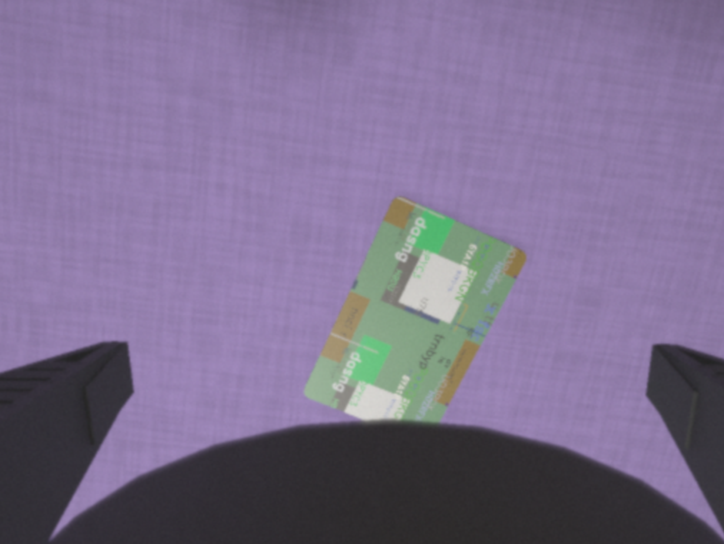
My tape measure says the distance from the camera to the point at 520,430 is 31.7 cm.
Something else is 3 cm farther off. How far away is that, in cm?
Going by the figure you gave, it's 34.7 cm.
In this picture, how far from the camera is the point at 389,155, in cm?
The depth of the point at 389,155 is 27.6 cm.
